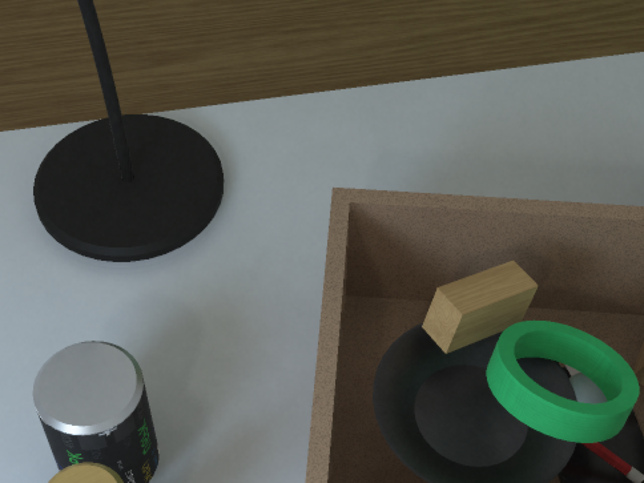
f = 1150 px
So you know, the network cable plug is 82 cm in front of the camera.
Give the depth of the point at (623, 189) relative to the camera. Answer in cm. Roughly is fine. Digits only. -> 103
